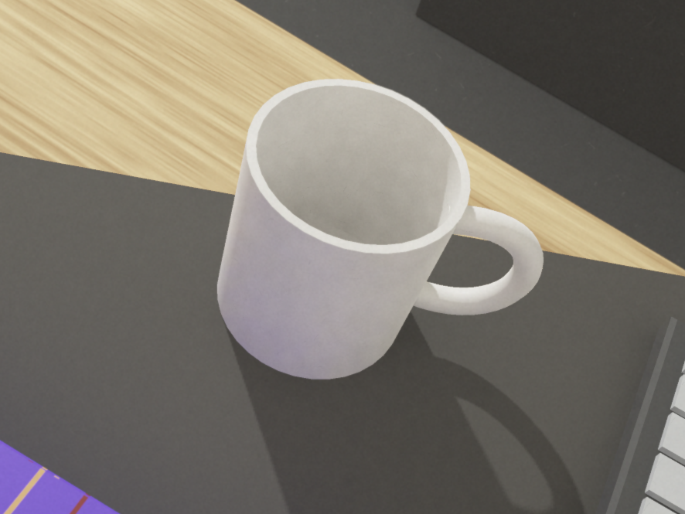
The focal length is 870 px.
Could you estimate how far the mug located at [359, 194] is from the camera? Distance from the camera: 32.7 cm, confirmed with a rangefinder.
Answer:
32.7 cm
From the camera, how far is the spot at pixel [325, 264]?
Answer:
about 25.4 cm
